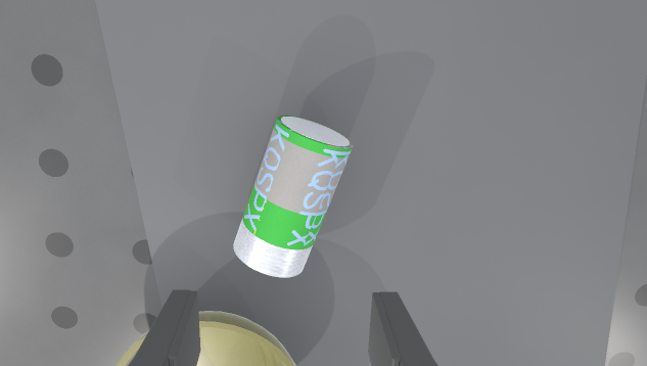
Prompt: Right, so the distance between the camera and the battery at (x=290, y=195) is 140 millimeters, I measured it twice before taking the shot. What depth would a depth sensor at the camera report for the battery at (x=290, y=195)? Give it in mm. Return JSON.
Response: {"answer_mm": 140}

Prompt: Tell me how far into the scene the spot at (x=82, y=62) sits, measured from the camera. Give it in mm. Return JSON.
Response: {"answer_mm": 147}

